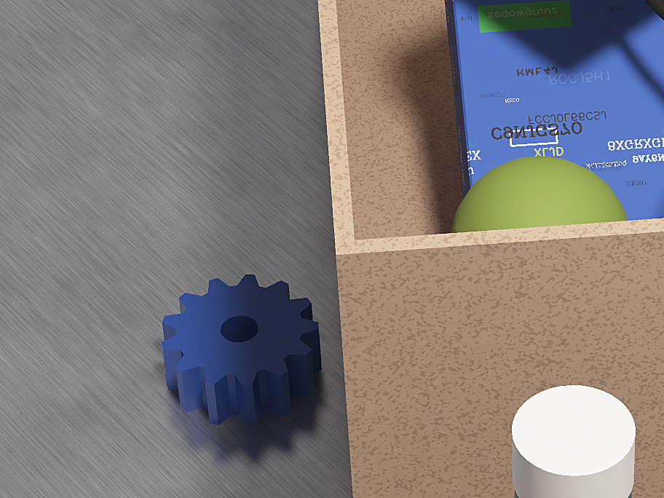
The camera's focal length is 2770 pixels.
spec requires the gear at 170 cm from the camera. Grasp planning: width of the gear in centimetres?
5.6
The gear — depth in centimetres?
98.8
